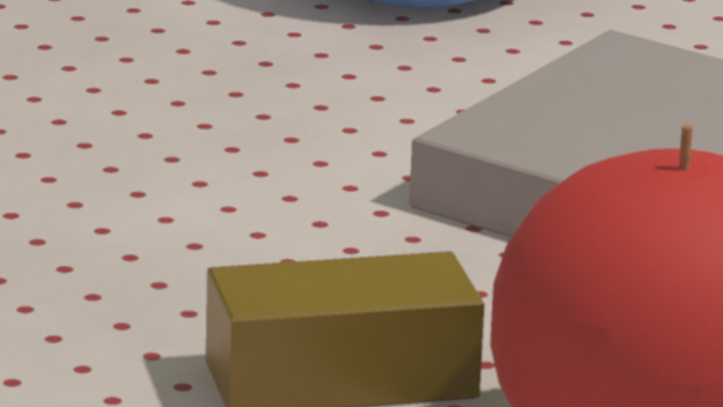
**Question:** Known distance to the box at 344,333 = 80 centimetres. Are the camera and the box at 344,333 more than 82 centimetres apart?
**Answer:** No.

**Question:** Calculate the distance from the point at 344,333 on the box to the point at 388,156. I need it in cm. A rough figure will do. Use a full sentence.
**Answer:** Going straight from the point at 344,333 on the box to the point at 388,156 covers 15 centimetres.

